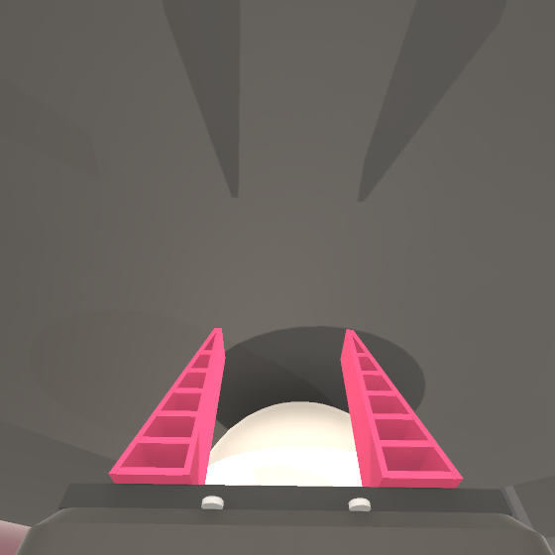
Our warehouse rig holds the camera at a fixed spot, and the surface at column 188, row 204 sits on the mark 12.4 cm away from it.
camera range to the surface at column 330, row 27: 8.9 cm
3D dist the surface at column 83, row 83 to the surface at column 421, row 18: 9.9 cm
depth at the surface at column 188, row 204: 12.4 cm
